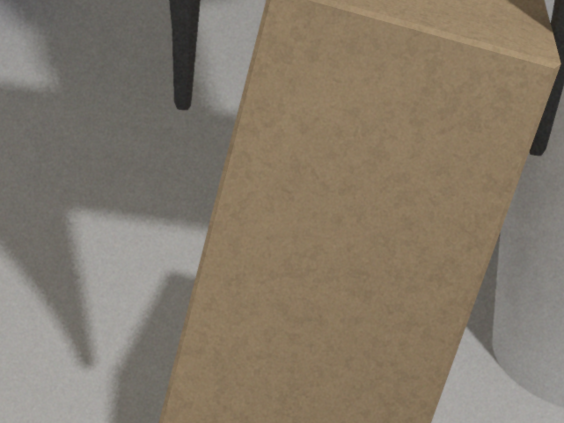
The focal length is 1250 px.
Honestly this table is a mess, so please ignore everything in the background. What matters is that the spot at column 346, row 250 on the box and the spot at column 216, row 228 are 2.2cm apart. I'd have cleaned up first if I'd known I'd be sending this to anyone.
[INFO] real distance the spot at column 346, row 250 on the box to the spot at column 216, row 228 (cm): 2.2
